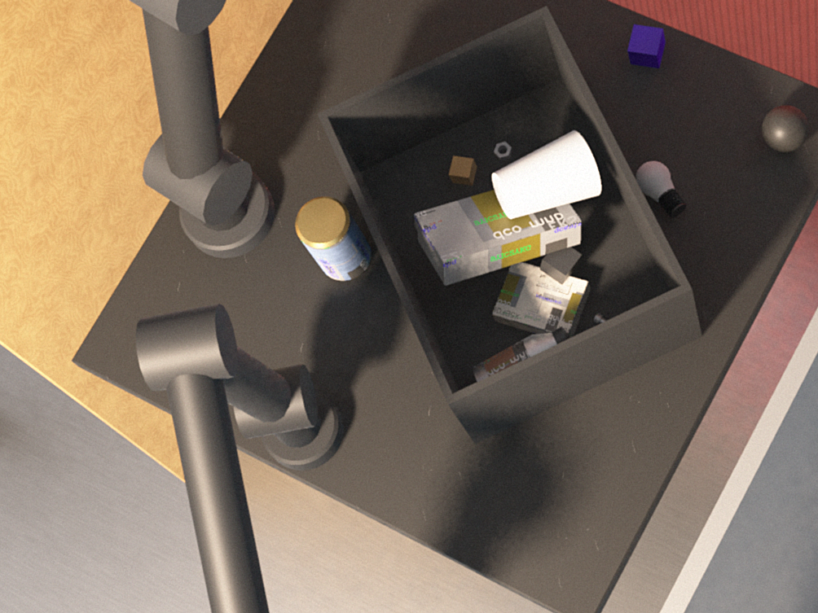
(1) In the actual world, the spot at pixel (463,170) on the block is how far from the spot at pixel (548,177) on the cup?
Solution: 0.19m.
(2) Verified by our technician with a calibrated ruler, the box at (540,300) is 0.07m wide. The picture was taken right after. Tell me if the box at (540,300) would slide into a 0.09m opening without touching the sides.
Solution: Yes.
